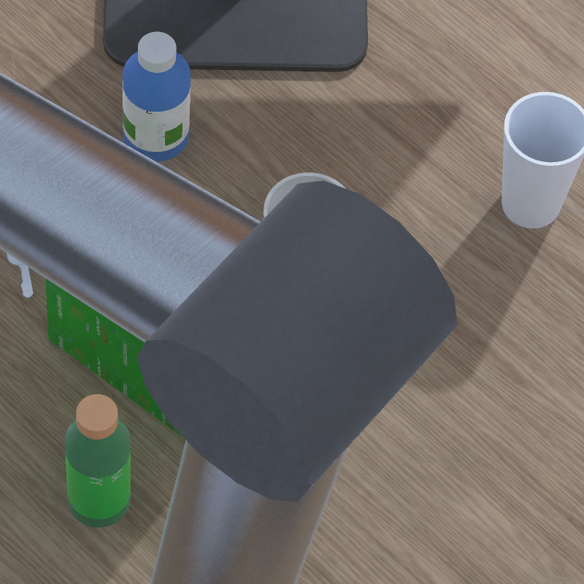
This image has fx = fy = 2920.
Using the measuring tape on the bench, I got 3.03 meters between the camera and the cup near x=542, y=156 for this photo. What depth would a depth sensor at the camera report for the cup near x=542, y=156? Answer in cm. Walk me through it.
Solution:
Depth ≈ 303.0 cm (your figure)
So the depth is 303.0 cm.
